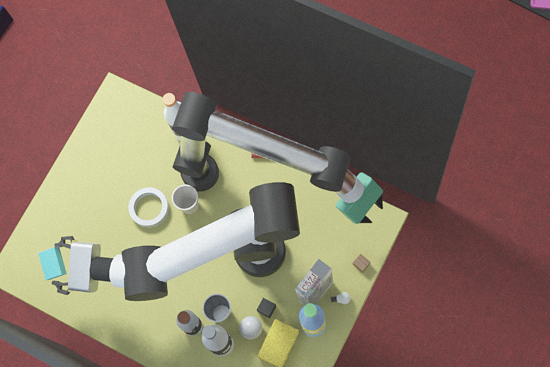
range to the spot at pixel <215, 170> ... 8.1 feet
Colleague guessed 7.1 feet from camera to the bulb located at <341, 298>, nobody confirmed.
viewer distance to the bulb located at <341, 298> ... 7.7 feet
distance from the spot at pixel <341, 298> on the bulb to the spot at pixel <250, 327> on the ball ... 0.8 feet
